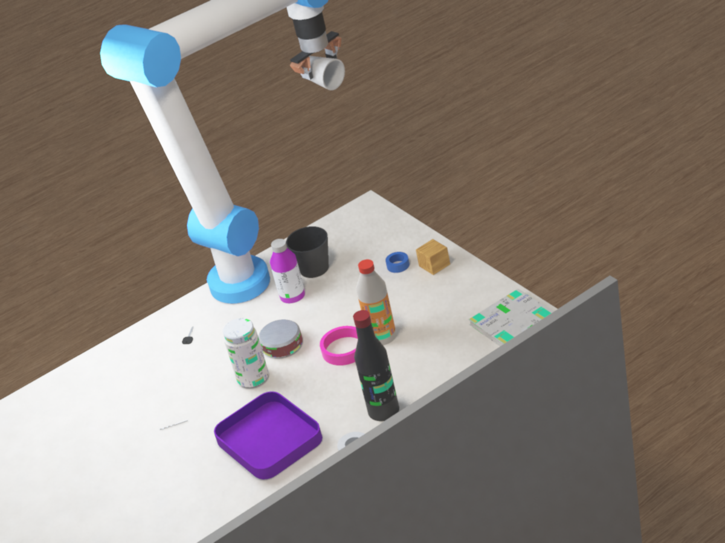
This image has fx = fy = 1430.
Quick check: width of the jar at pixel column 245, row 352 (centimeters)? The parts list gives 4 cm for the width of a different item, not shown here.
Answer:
6 cm
